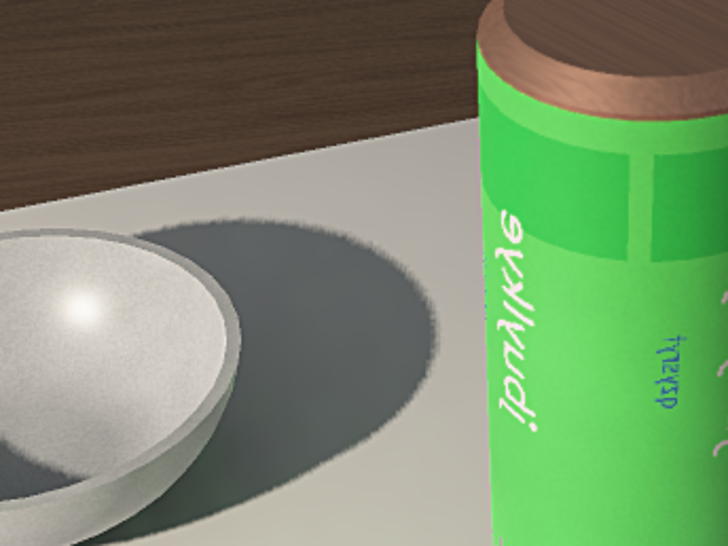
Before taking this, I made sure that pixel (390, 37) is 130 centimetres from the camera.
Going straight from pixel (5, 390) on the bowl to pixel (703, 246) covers 20.6 centimetres.
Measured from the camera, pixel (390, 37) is 130 centimetres away.
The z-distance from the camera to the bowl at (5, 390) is 45.4 centimetres.
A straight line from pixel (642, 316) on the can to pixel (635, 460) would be 3 centimetres long.
